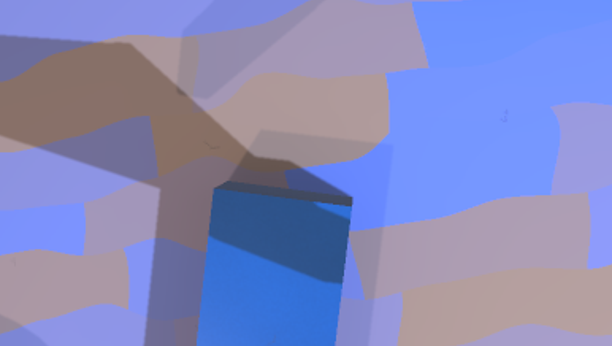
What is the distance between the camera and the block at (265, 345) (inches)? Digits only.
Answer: 6.8
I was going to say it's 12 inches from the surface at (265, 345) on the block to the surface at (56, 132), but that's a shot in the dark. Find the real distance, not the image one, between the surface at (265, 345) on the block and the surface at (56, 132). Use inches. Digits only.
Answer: 3
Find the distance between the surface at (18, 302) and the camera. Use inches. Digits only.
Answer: 7.7
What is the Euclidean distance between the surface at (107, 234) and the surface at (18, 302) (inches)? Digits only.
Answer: 1.3
